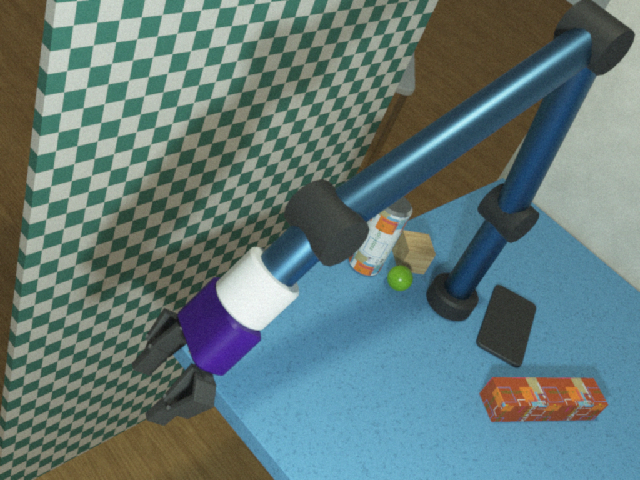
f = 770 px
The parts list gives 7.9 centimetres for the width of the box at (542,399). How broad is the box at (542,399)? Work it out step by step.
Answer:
Actual size = 7.9 cm, as given
Answer: 7.9 cm
